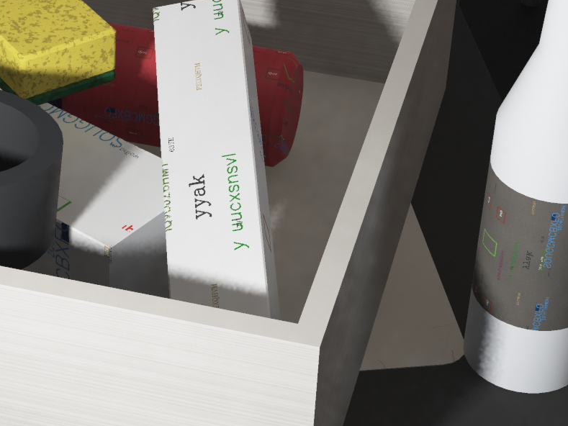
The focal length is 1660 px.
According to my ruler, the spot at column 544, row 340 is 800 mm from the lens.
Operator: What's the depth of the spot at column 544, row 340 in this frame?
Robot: Depth: 800 mm.
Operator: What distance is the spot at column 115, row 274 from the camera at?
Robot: The depth is 784 mm.
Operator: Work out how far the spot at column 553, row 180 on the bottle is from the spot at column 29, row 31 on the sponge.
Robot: It comes to 288 mm.
